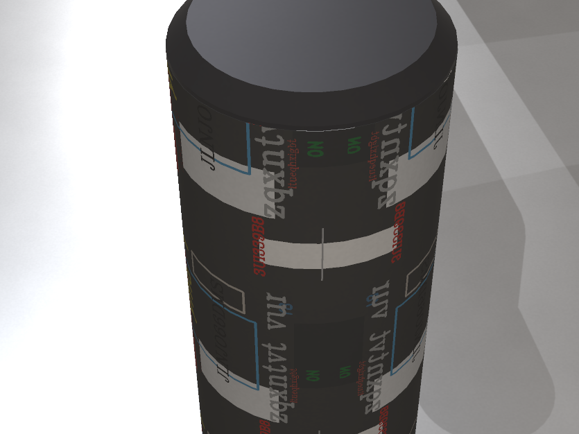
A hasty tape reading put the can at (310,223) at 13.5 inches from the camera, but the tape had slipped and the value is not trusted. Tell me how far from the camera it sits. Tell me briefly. Approximately 8.3 inches.
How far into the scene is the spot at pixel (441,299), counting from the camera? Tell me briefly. Its depth is about 13.6 inches.
